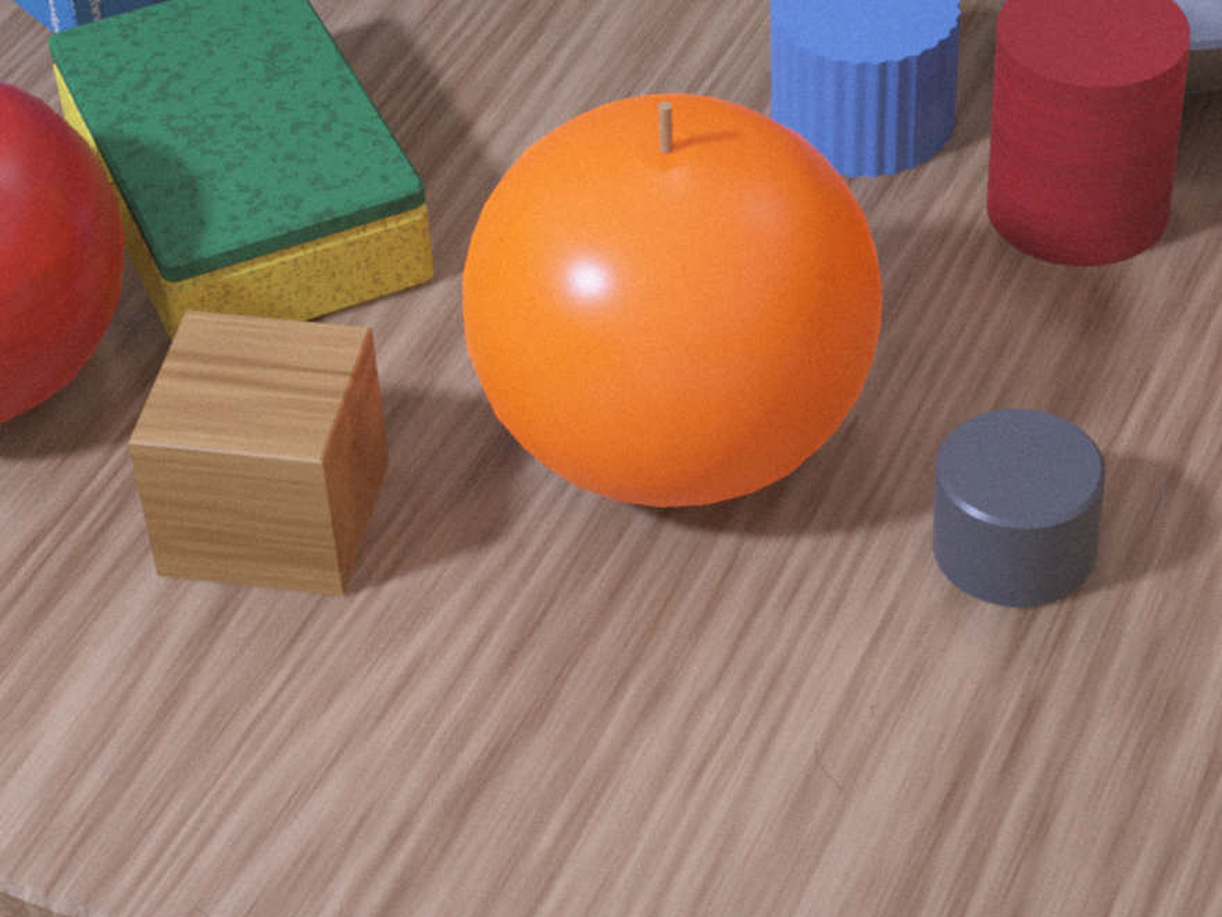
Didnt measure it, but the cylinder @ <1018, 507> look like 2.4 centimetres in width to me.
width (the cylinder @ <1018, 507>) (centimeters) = 3.1
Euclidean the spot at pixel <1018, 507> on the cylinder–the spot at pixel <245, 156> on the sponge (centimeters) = 18.5
